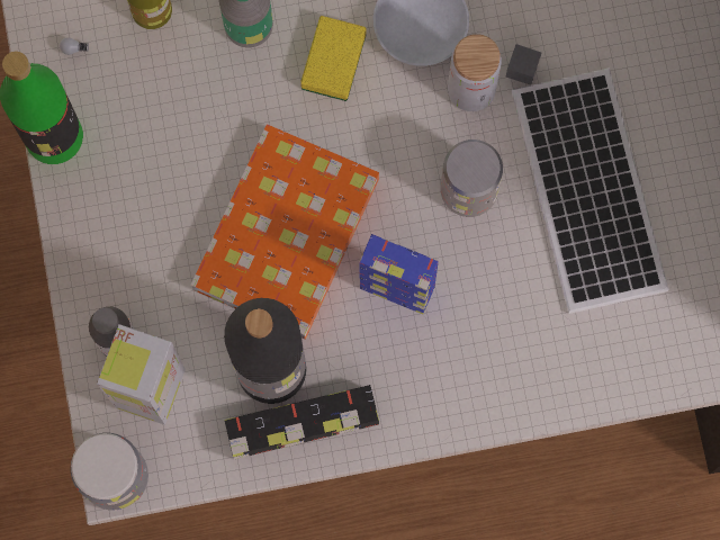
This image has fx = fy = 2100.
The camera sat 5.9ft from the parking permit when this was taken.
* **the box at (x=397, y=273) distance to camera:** 8.3ft.
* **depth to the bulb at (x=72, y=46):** 8.9ft.
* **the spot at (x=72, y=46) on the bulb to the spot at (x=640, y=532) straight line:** 4.4ft.
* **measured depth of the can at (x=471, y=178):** 8.5ft.
